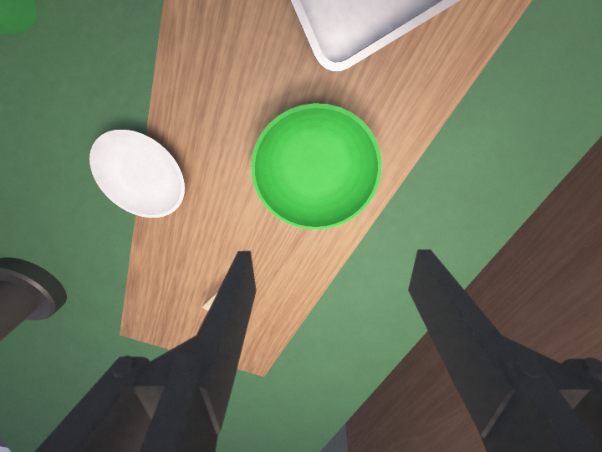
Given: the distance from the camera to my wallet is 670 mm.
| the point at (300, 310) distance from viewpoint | 333 mm |
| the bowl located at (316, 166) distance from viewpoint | 229 mm |
